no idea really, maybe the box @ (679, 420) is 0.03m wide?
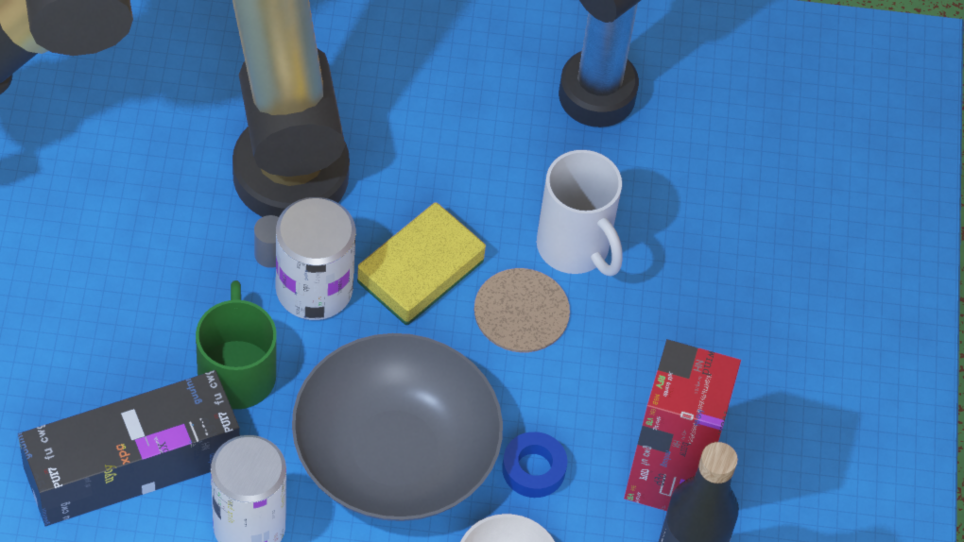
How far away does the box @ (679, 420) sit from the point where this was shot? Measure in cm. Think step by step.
True size ≈ 6.7 cm
Edge pixels: (644, 418), (719, 439)
Size in pixels = √((719 − 644)² + (439 − 418)²) = 78 px
Focal length ≈ 2760 px
Distance = focal length × true size / size in pixels = 2760 × 6.7 / 78 = 237.1 cm
